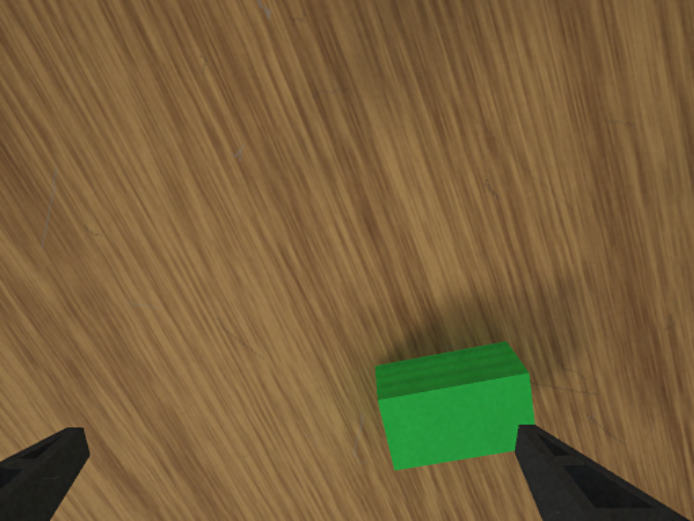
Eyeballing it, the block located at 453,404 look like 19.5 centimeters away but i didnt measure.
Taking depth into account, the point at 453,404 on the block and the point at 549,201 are 6.5 centimeters apart.
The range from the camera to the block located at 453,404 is 11.9 centimeters.
